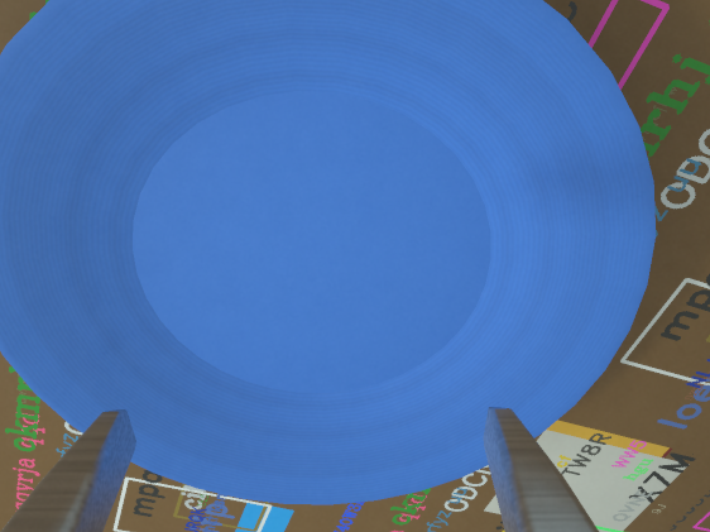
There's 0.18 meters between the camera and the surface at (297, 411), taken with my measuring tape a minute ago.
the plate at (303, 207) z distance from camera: 0.144 meters.
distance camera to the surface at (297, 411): 0.18 meters.
